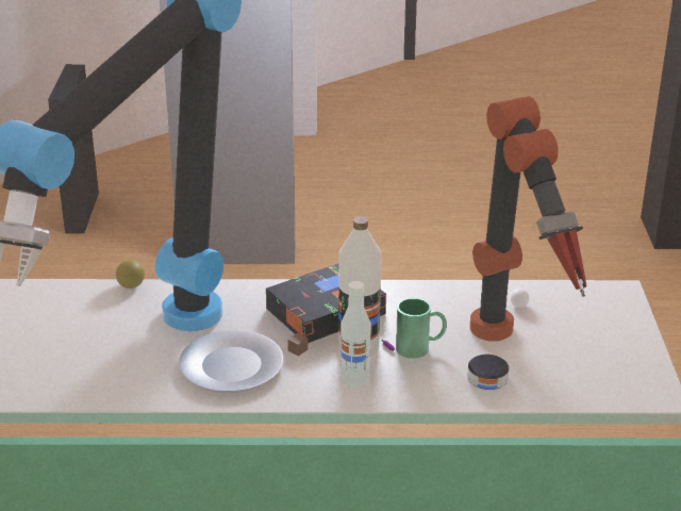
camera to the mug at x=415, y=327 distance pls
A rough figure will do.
The depth is 2.6 metres.
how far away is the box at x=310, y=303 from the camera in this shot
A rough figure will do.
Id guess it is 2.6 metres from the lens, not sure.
The camera is 2.7 metres from the box at x=310, y=303.
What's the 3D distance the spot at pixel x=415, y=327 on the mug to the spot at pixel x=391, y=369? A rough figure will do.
approx 0.1 metres
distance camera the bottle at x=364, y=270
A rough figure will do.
The camera is 2.5 metres from the bottle at x=364, y=270.
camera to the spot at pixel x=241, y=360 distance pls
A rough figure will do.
Estimated at 2.6 metres.
